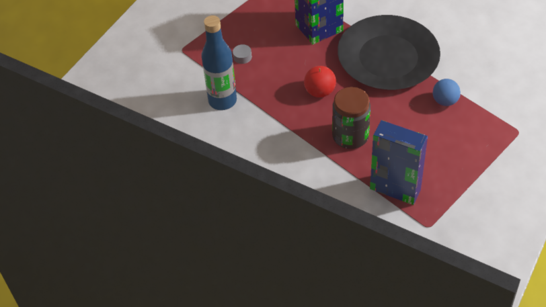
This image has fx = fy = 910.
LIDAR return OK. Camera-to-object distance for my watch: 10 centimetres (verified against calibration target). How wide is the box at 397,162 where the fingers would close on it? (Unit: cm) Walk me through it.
Depth ≈ 163.9 cm
Endpoints: (372, 159), (423, 165)
Apparent span = √((423 - 372)² + (165 - 159)²) = 51 px
Real span = depth × apparent span / focal length = 163.9 × 51 / 910 = 9.2 cm
